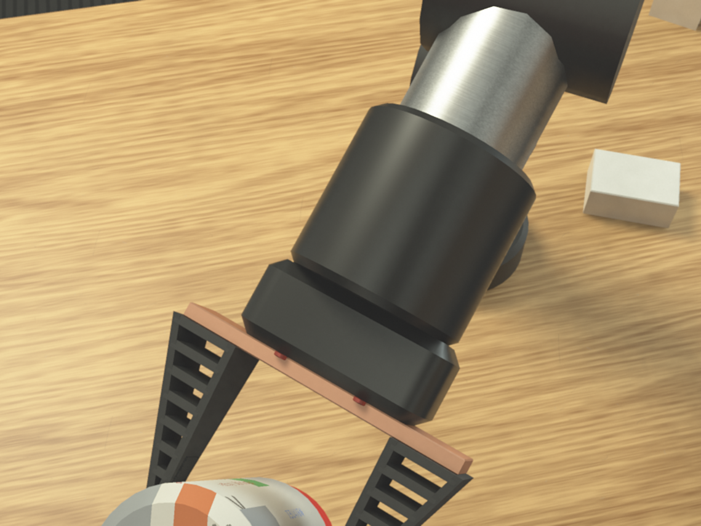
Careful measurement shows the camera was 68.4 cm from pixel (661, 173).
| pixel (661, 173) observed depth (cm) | 68.4 |
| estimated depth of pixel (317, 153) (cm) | 73.1 |
